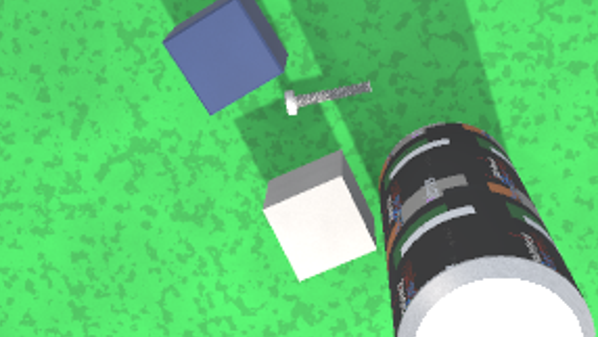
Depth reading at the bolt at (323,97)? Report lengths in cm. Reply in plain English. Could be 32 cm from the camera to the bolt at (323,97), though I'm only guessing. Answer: It's 36.3 cm away.
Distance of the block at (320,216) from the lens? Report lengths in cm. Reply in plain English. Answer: It's 35.1 cm away.
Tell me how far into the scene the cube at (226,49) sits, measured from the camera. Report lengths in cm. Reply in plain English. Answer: It's roughly 33.3 cm from the lens.
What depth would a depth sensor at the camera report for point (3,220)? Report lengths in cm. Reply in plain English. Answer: Maybe 39.1 cm.
